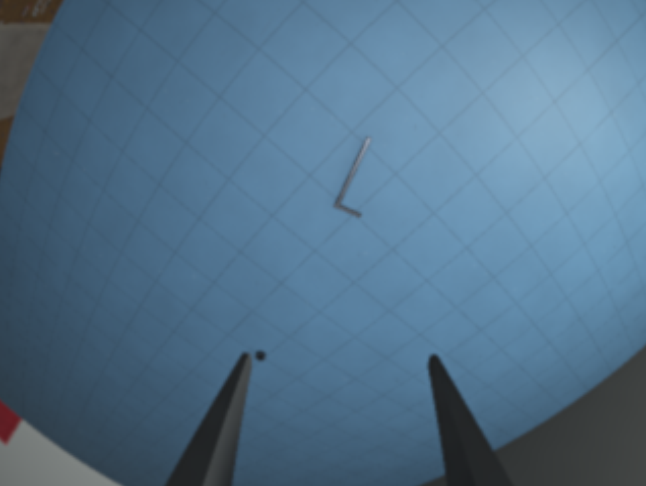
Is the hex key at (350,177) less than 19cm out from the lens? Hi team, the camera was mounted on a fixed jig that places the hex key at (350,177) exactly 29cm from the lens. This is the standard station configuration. No.
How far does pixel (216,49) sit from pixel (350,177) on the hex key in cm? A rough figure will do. Straight line: 16cm.
